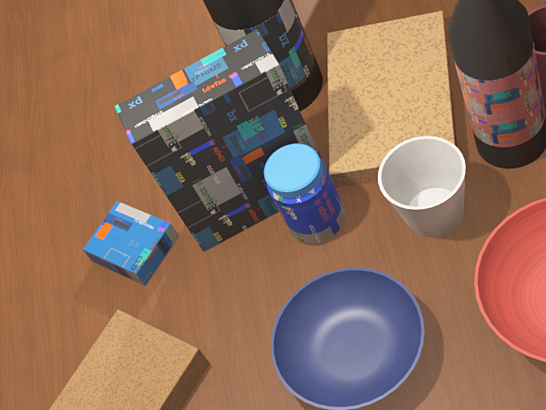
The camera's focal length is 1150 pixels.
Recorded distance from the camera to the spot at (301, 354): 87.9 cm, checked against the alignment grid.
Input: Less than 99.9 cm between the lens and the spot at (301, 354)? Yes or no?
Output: Yes.
